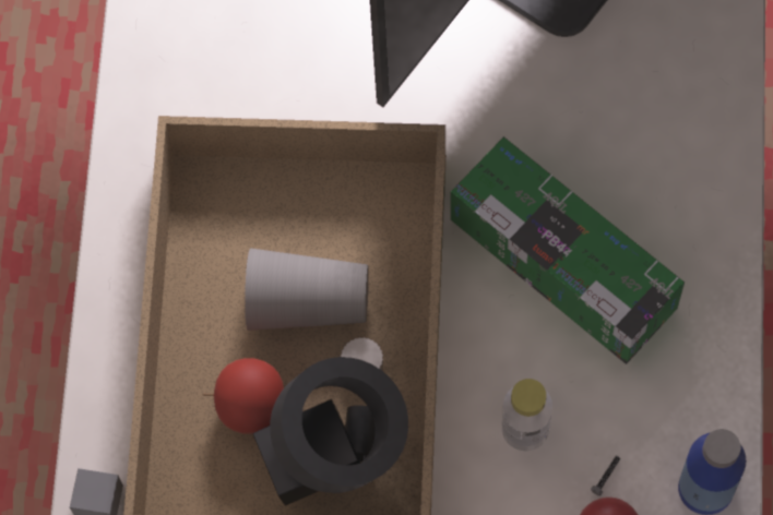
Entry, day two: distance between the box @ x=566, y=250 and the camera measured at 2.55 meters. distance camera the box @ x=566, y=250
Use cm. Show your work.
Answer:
Depth ≈ 255.0 cm (from the question)
So the depth is 255.0 cm.
